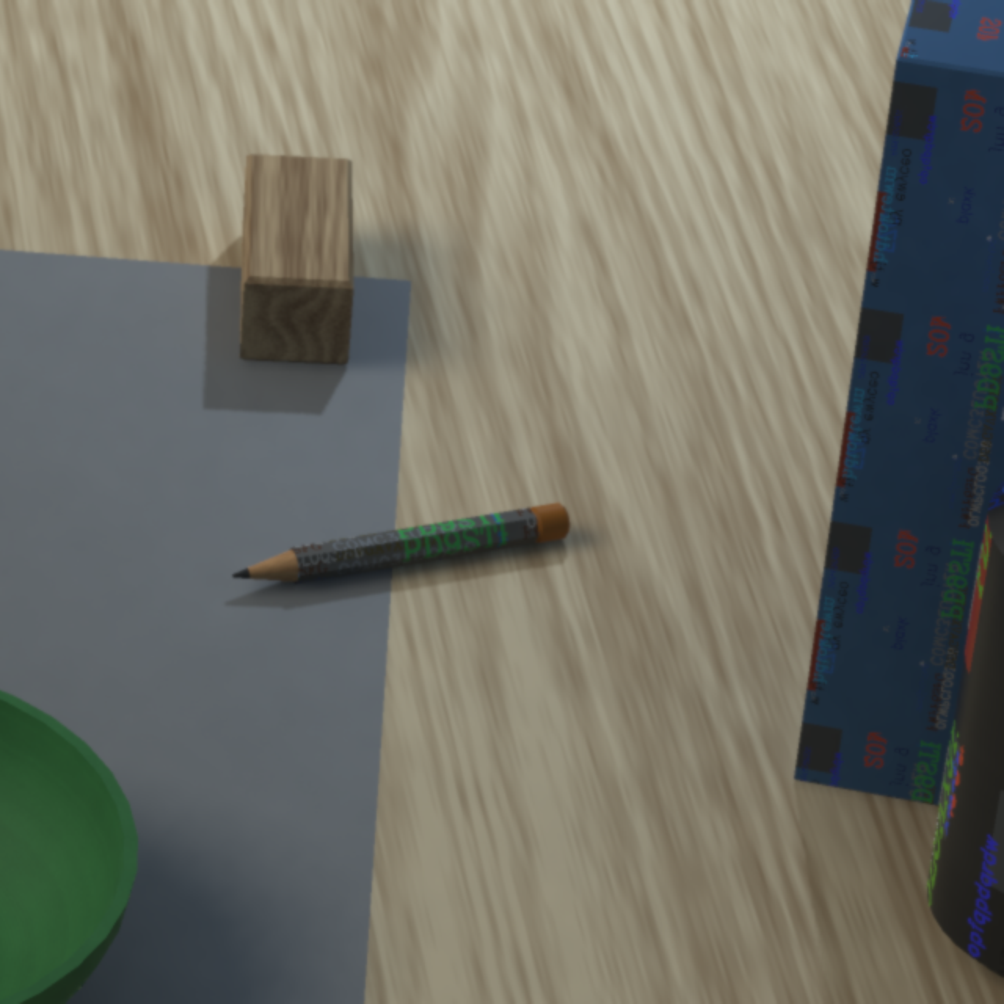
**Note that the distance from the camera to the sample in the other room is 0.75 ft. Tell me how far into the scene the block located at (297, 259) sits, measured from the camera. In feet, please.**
4.3 ft.

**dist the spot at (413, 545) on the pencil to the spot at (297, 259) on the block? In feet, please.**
0.4 ft.

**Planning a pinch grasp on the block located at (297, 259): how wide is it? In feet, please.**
0.1 ft.

